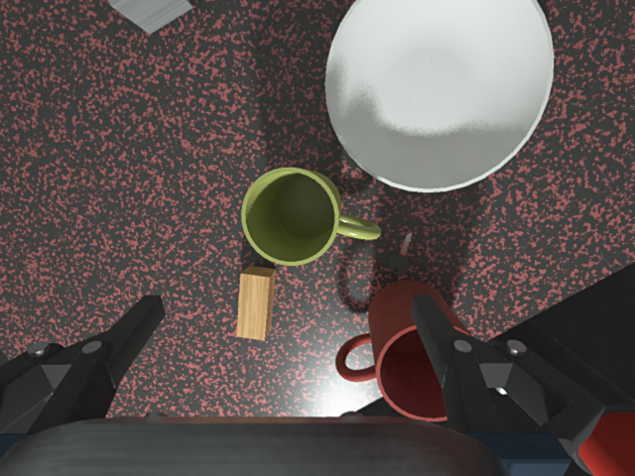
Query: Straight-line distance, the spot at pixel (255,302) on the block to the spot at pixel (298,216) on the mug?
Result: approximately 98 mm
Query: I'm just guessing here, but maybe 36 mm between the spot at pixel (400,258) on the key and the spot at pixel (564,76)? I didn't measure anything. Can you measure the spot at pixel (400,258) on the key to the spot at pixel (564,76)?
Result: approximately 218 mm
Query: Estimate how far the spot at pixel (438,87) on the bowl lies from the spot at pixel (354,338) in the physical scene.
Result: approximately 253 mm
